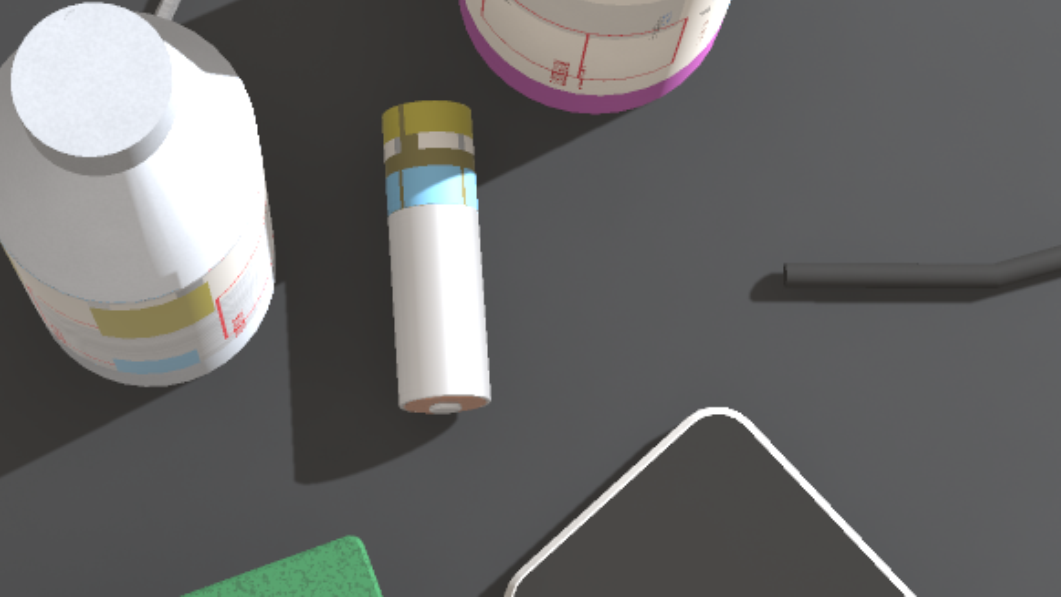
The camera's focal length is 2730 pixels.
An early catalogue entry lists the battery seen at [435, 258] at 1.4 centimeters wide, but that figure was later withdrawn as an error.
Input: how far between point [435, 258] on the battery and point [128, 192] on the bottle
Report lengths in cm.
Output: 11.9 centimeters.
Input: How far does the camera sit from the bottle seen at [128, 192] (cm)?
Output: 52.1 centimeters.
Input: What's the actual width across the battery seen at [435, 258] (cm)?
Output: 2 centimeters.
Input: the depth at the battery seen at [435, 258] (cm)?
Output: 62.2 centimeters.
